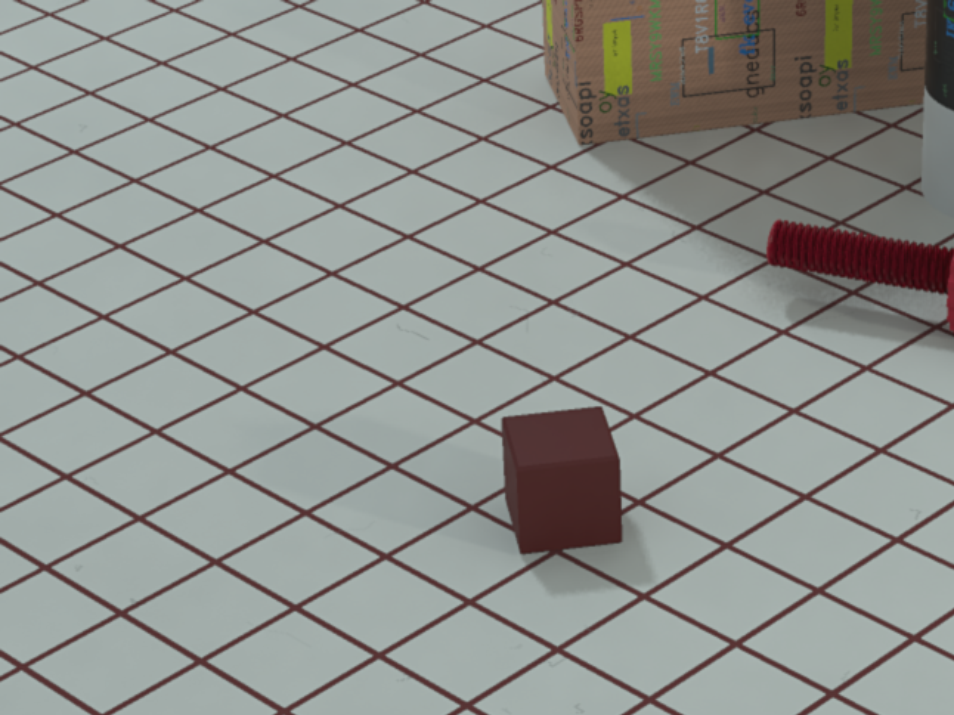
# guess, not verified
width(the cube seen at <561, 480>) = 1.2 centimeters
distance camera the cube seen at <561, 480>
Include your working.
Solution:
Physical size: about 3.4 cm
Edges: (505, 486), (620, 473)
Size in pixels = sqrt((620 - 505)^2 + (486 - 473)^2) = 116 px
Focal length: about 3200 px
Depth = focal length * physical size / size in pixels = 3200 * 3.4 / 116 = 93.8 cm
